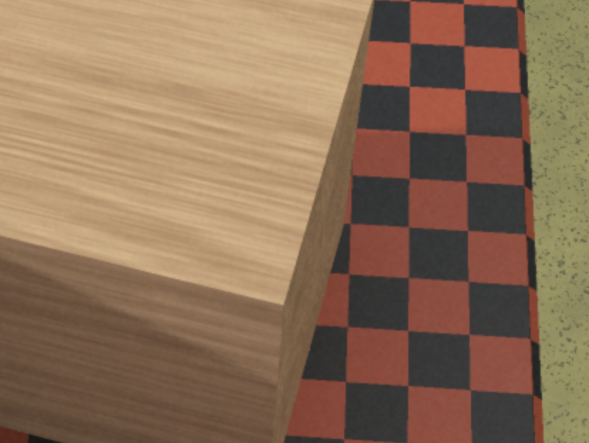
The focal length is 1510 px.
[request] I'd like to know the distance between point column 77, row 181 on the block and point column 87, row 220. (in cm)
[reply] 0.6 centimeters.
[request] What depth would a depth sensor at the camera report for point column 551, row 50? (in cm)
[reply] 136 centimeters.
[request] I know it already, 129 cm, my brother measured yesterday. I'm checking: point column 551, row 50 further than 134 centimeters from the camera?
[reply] No.
